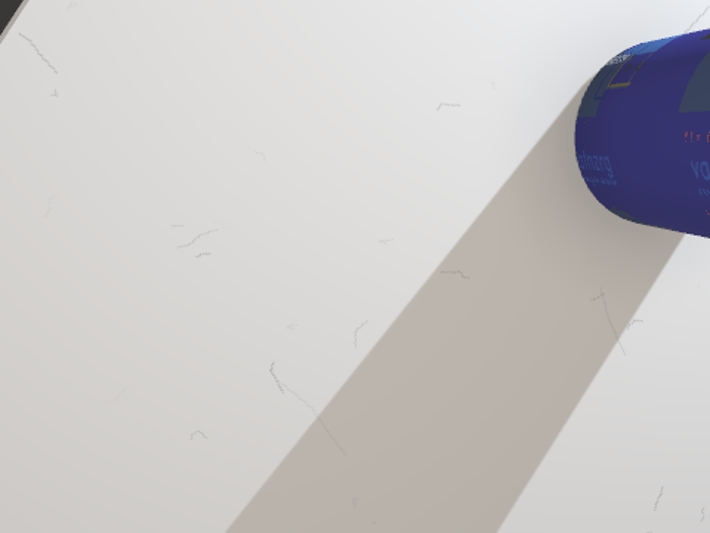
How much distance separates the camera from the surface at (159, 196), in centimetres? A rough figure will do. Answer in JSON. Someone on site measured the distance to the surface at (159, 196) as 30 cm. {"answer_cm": 30}
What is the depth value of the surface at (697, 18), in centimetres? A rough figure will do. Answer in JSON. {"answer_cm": 33}
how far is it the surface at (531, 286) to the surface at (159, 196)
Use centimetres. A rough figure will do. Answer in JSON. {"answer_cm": 15}
